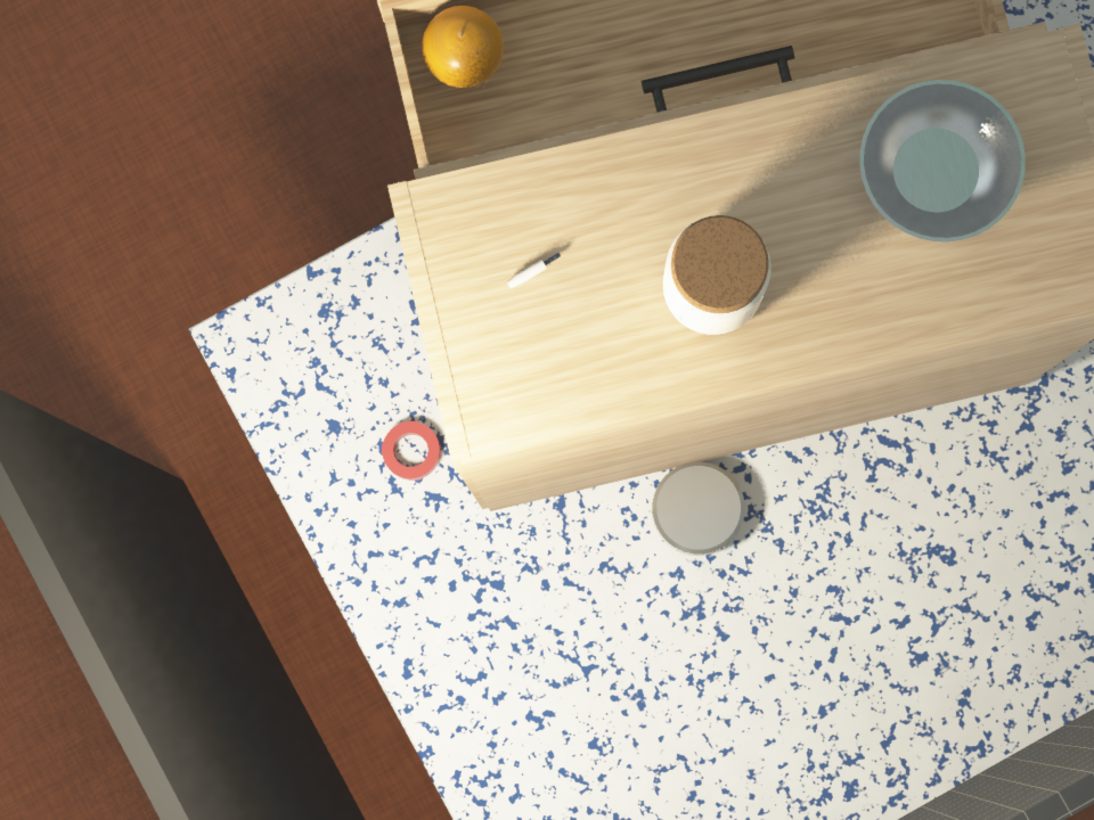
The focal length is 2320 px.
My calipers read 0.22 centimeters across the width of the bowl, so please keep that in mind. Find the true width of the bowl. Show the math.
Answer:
0.22 centimeters can't be right, so I'll go by the picture.
Depth ≈ 169.1 cm
Endpoints: (860, 160), (1025, 160)
Apparent size = 1025 − 860 = 165 px
Real size = depth × apparent size ÷ focal length = 169.1 × 165 ÷ 2320 = 12.0 cm
